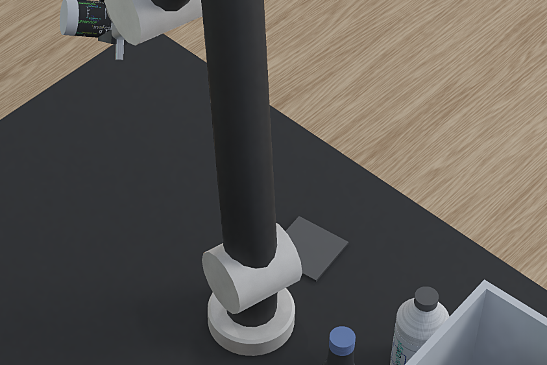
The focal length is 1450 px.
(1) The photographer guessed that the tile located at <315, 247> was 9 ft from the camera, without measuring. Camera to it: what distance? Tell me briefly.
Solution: Depth: 6.7 ft.
